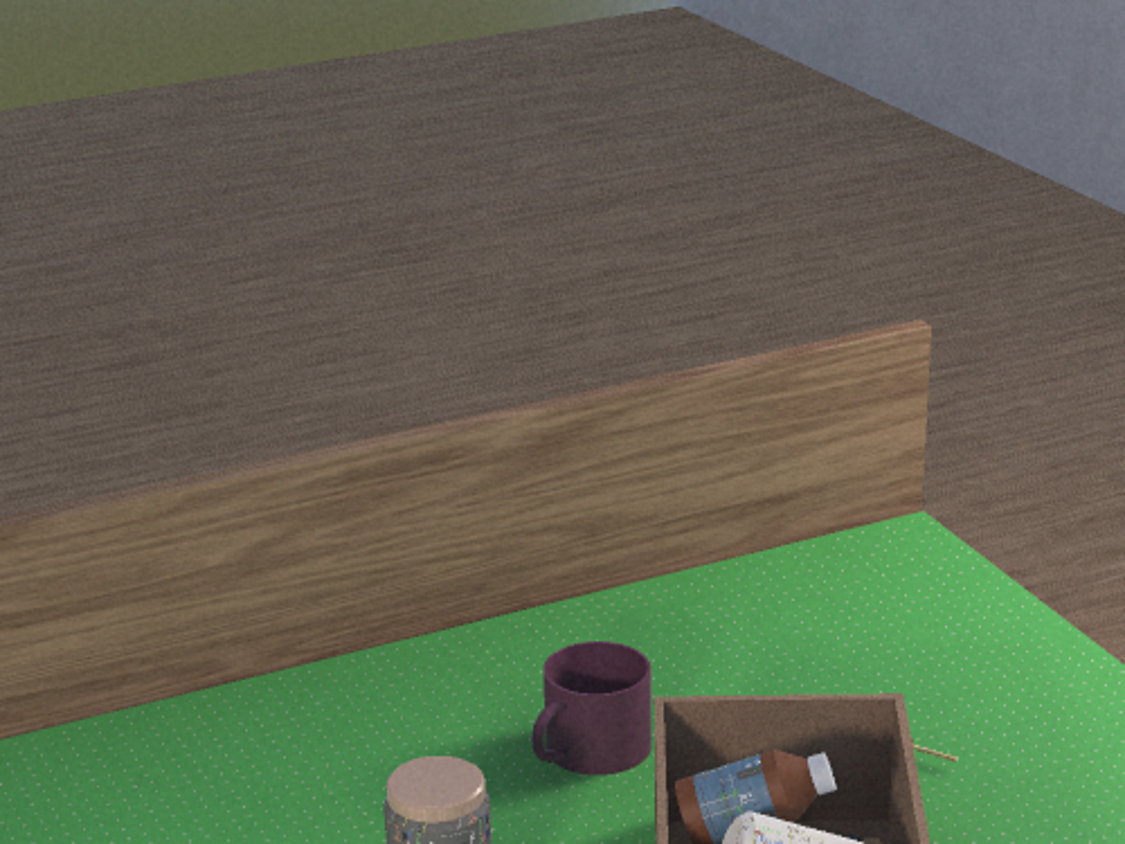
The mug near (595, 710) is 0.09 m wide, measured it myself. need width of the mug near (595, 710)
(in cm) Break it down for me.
Physical size = 9.0 cm (as stated)
Answer: 9.0 cm
